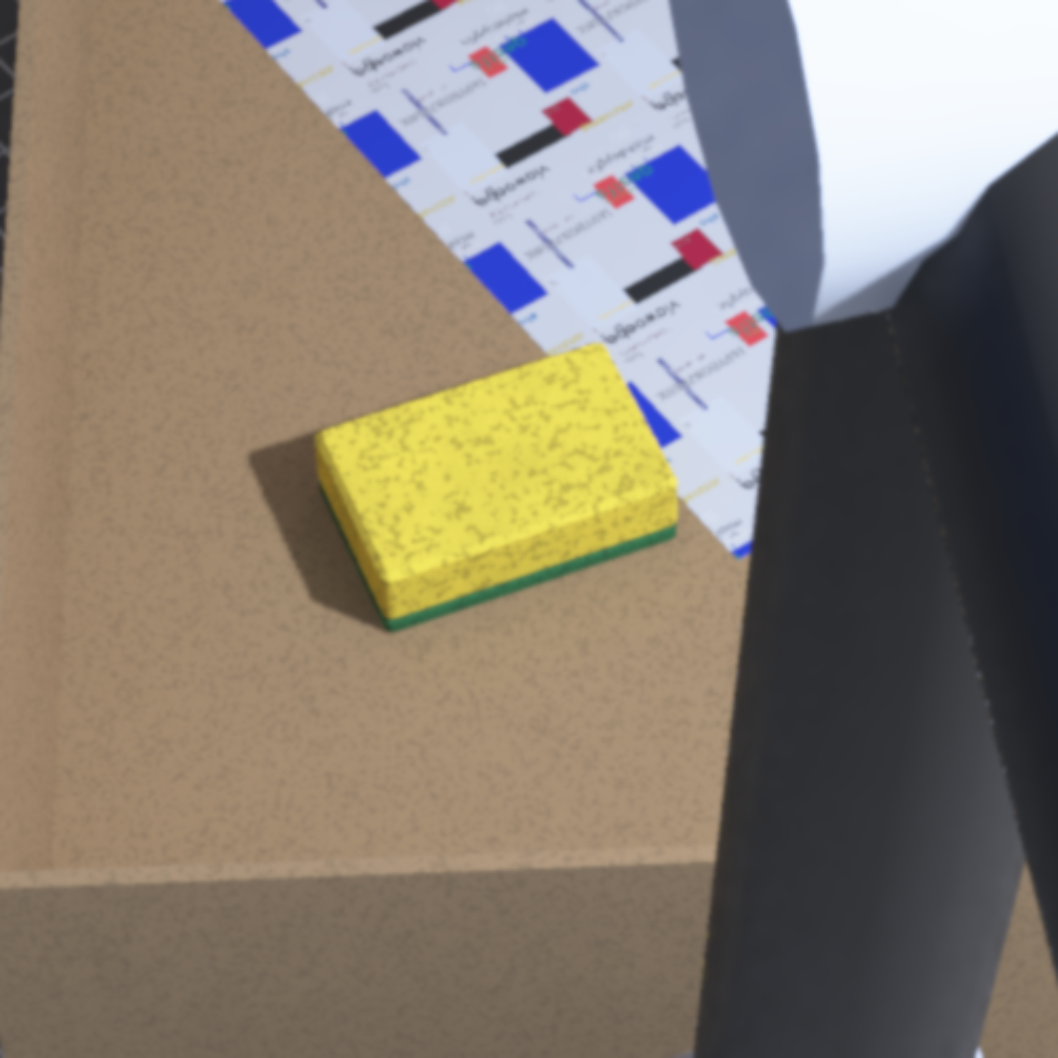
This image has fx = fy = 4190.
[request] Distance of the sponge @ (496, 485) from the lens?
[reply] 1.184m.
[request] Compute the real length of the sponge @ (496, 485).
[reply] 0.093m.
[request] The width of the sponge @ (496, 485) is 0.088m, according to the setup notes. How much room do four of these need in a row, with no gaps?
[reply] 0.352m.
